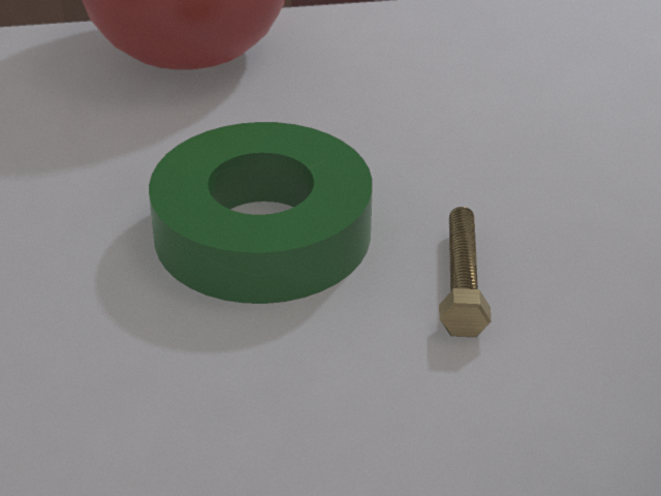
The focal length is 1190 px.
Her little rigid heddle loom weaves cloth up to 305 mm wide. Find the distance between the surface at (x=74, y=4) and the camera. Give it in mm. approx. 1659 mm
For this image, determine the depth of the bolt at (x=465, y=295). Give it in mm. approx. 329 mm
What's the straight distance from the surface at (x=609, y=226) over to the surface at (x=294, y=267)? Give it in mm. approx. 105 mm
